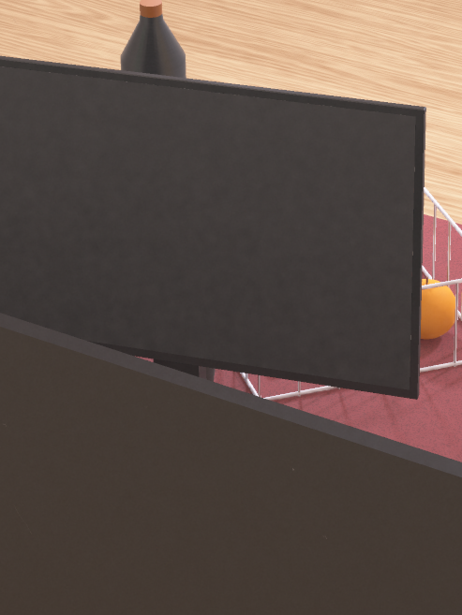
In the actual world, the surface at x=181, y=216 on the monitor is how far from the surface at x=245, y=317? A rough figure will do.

I'd say 14 centimetres.

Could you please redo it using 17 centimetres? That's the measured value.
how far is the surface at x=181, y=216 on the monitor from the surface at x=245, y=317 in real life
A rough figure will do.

I get 17 centimetres.

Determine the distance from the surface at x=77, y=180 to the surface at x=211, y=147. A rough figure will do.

Straight line: 21 centimetres.

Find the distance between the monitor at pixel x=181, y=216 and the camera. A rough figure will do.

324 centimetres.

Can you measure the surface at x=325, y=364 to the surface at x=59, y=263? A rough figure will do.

40 centimetres

